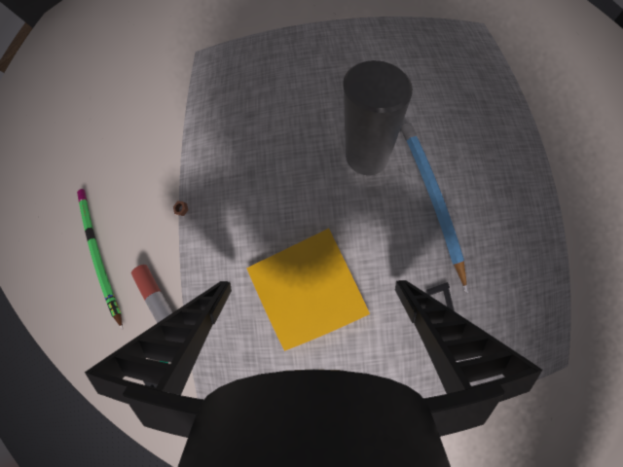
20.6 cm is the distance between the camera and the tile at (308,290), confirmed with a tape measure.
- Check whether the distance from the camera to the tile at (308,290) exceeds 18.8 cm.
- yes
